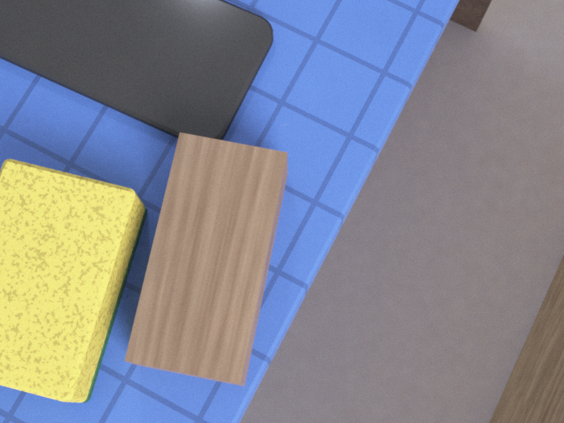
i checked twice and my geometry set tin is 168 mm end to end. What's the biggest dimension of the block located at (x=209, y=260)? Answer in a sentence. Along its longest axis, the block located at (x=209, y=260) measures 106 mm.
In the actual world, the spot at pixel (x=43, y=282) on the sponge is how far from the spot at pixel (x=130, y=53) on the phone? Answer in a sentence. The Euclidean distance from the spot at pixel (x=43, y=282) on the sponge to the spot at pixel (x=130, y=53) on the phone measures 128 mm.
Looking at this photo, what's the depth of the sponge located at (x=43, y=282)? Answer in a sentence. The depth of the sponge located at (x=43, y=282) is 347 mm.
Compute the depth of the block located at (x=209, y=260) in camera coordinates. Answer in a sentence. The distance between the lens and the block located at (x=209, y=260) is 351 mm.
